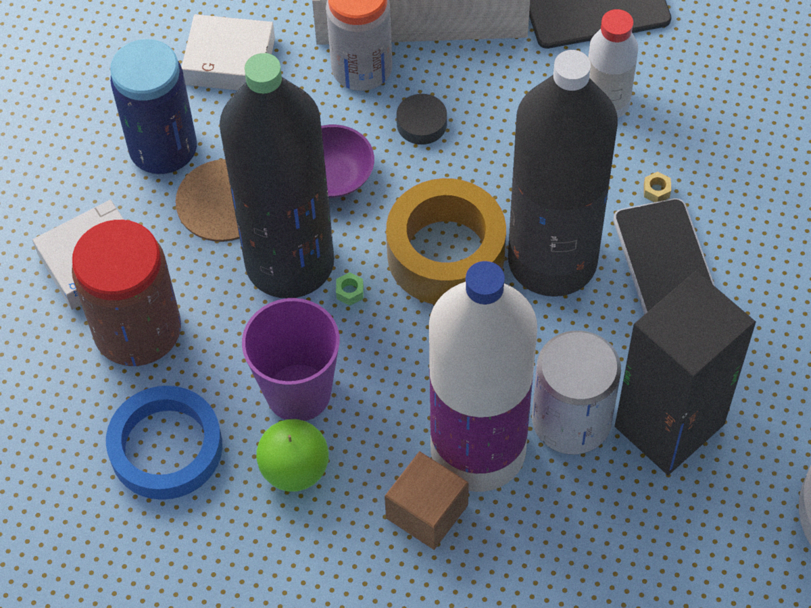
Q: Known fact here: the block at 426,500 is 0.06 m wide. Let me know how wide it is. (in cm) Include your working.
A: Actual span ≈ 6.0 cm, as given
So the width is 6.0 cm.
